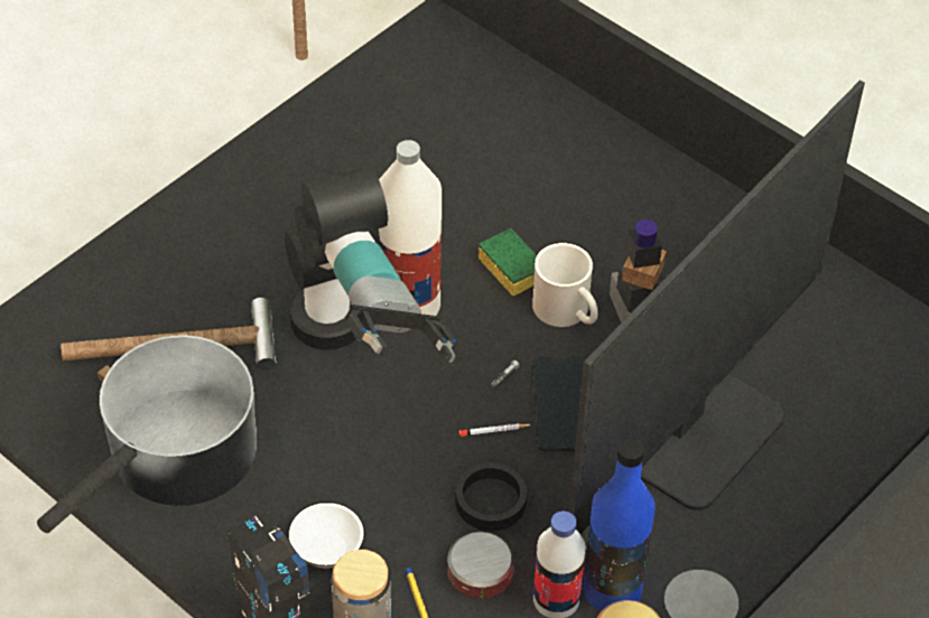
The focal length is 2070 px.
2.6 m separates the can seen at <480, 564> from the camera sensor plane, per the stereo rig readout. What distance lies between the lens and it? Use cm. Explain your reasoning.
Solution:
Depth = 260.0 cm (given)
So the depth is 260.0 cm.
